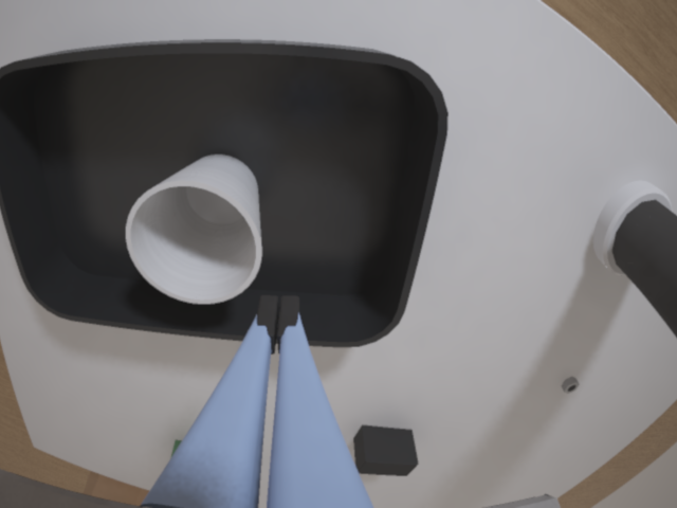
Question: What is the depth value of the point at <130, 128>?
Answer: 239 millimeters.

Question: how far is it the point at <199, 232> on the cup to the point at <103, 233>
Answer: 93 millimeters.

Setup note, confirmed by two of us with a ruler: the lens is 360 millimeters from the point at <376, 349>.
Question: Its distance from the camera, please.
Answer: 360 millimeters.

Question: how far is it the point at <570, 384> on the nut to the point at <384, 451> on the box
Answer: 235 millimeters.

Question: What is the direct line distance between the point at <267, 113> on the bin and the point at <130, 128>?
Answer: 96 millimeters.

